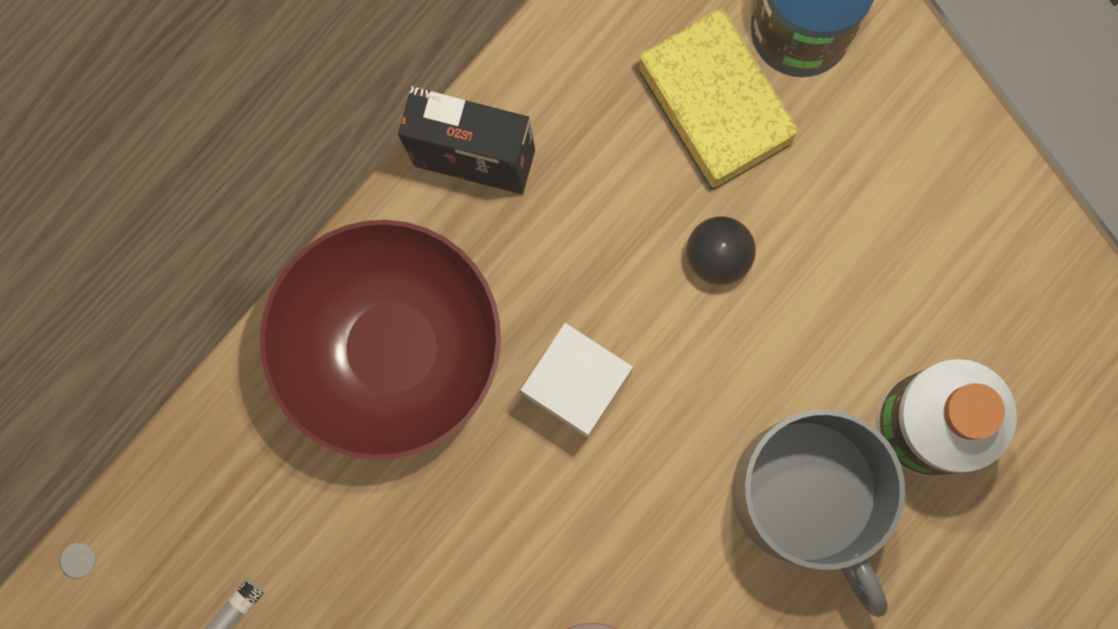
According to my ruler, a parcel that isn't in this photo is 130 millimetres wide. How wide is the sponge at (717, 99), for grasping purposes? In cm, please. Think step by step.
Distance from the camera ≈ 95.9 cm
Edge pixels: (672, 125), (762, 71)
Span in the image = √((762 - 672)² + (125 - 71)²) = 105 px
Focal length ≈ 1550 px
Physical span = distance from the camera · span in the image / focal length = 95.9 · 105 / 1550 = 6.5 cm
